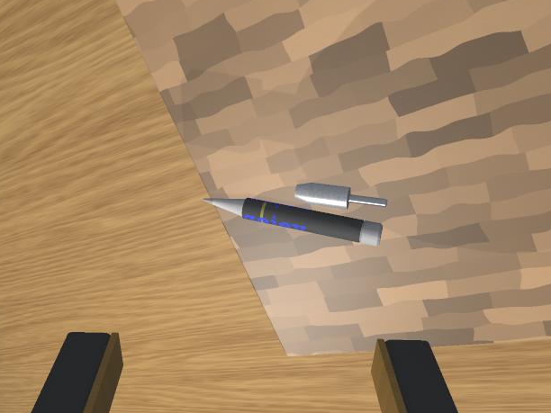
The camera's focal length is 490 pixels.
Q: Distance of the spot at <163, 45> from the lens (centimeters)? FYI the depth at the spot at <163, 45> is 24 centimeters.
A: The spot at <163, 45> has a depth from the camera of 24 cm.
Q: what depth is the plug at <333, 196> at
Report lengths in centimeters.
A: The plug at <333, 196> is at a depth of 23.9 cm.
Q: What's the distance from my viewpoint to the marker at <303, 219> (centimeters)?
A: The marker at <303, 219> is at a depth of 25 cm.
